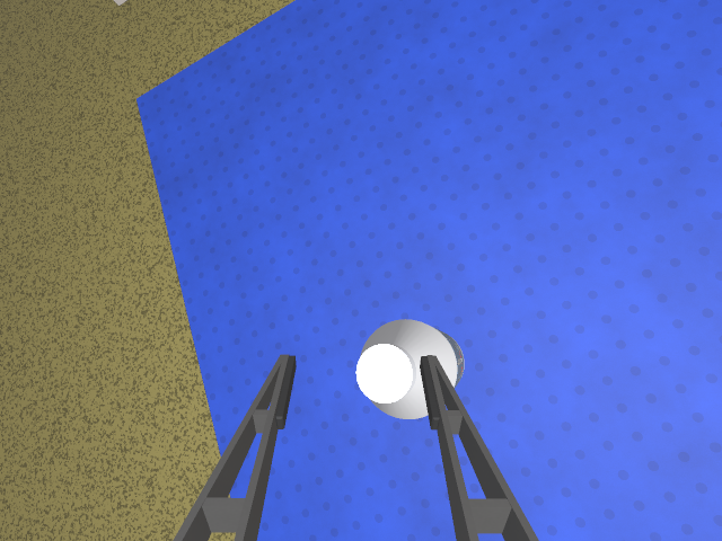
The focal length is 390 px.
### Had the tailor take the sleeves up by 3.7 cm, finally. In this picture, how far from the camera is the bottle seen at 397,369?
about 20.3 cm

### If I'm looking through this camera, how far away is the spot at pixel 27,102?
about 211.9 cm

